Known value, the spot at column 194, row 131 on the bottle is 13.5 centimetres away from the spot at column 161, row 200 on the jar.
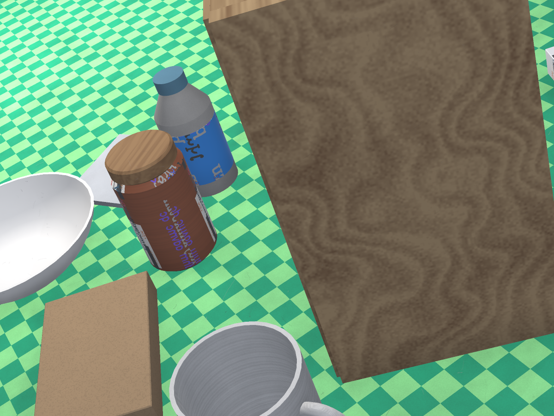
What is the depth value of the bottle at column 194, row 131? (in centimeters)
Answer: 104.2 cm
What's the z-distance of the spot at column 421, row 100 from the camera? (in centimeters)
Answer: 63.9 cm
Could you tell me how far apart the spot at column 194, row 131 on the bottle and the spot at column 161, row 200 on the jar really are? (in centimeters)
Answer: 13.5 cm
